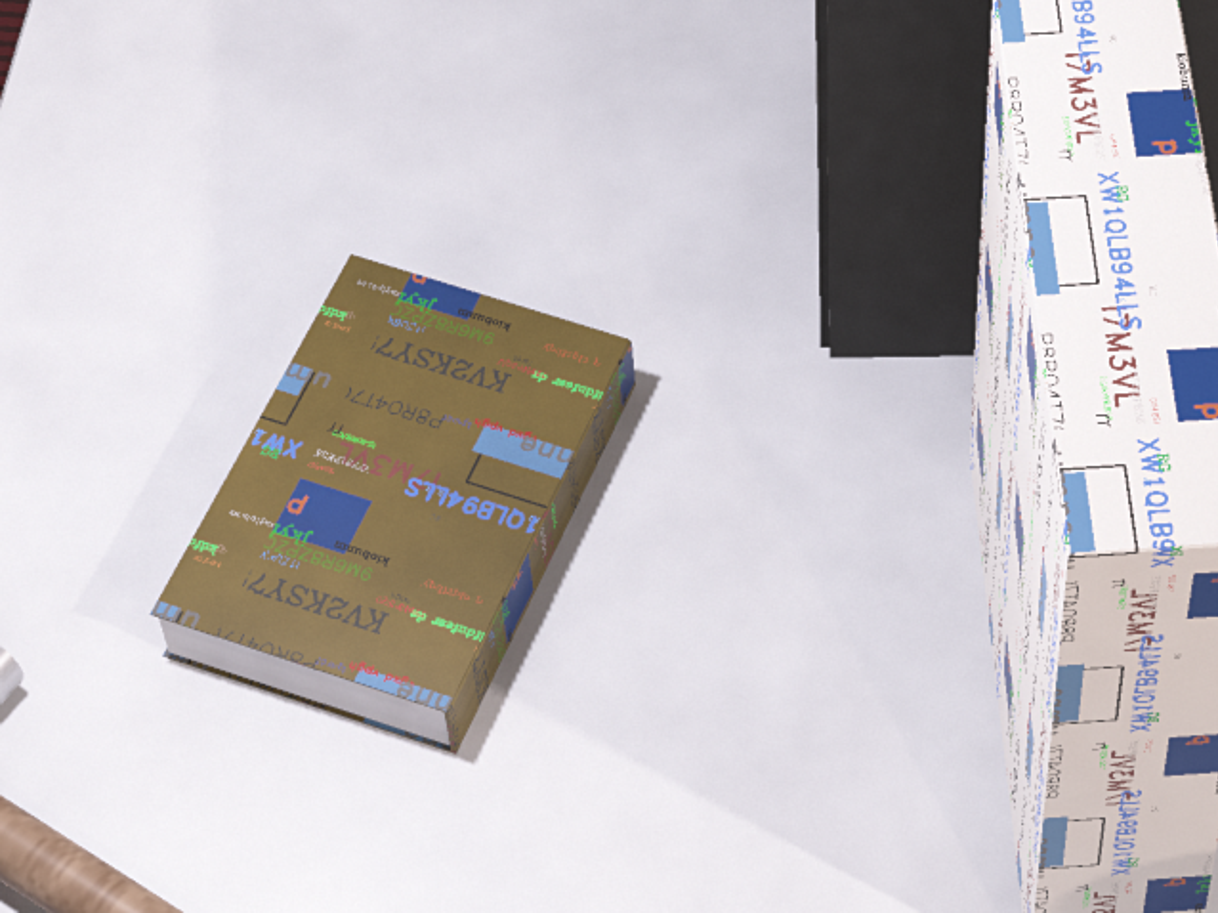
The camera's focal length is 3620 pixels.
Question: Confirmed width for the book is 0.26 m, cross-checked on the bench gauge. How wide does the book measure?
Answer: 0.26 m.

